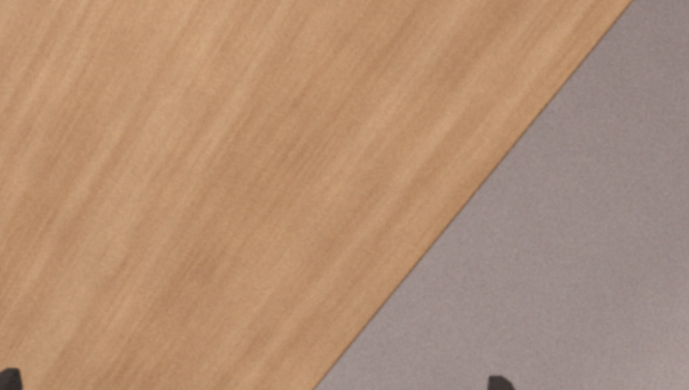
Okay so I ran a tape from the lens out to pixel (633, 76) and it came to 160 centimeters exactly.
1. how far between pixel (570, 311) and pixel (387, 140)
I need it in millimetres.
1379
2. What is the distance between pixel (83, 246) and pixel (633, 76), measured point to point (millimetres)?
1319
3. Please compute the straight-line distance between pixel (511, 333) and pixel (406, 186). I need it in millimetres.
1359
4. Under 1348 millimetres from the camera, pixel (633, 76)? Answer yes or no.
No
